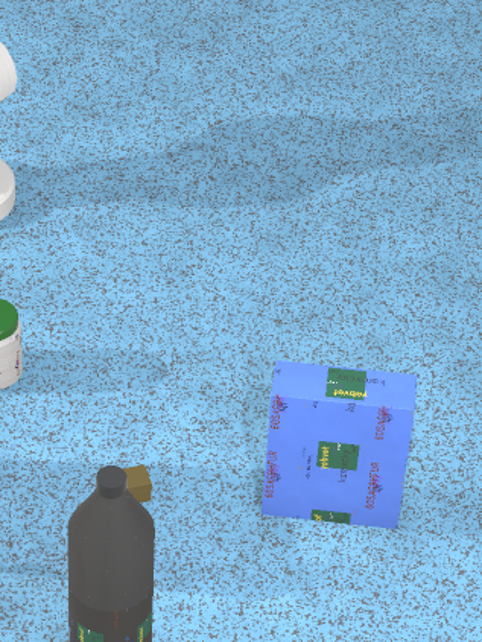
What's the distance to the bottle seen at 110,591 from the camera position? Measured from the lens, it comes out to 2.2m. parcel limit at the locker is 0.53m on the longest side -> 2.2m
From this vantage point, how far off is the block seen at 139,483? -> 2.5m
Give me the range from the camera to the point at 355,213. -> 2.9m
